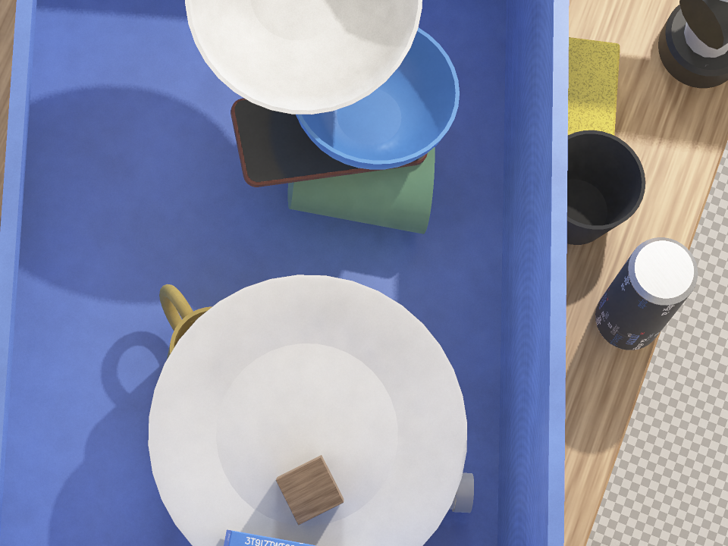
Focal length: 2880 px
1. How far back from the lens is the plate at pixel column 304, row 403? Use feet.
7 ft.
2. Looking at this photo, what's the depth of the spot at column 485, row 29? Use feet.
7.6 ft.
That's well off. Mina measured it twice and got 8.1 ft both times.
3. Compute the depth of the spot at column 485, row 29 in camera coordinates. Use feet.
8.1 ft.
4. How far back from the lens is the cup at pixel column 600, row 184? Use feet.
8 ft.
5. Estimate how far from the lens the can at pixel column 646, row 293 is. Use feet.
7.4 ft.
